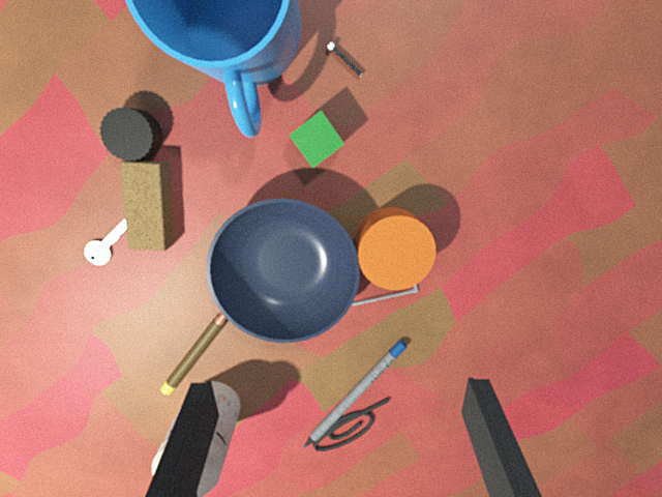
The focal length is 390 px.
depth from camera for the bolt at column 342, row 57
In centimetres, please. 29.2 cm, roughly.
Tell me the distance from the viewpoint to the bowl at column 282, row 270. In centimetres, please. I'd say 33.9 cm.
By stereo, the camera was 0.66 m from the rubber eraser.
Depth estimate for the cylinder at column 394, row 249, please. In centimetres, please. 30.2 cm or so.
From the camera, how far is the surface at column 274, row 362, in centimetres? Roughly 36.8 cm from the viewpoint.
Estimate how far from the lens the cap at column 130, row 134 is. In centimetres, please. 28.9 cm.
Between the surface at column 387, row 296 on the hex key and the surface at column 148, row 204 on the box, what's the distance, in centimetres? Roughly 21 cm.
